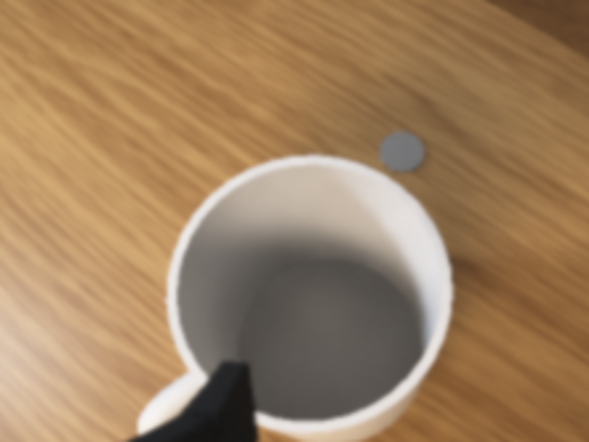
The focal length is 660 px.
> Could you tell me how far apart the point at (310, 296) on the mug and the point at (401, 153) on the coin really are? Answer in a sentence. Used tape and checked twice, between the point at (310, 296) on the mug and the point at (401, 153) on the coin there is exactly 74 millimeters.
Taking depth into account, the point at (310, 296) on the mug and the point at (401, 153) on the coin are 74 millimeters apart.
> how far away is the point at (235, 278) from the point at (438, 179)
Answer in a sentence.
The vector from the point at (438, 179) to the point at (235, 278) has a length of 100 millimeters.
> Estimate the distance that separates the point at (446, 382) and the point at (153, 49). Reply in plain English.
Straight-line distance, the point at (446, 382) to the point at (153, 49): 209 millimeters.
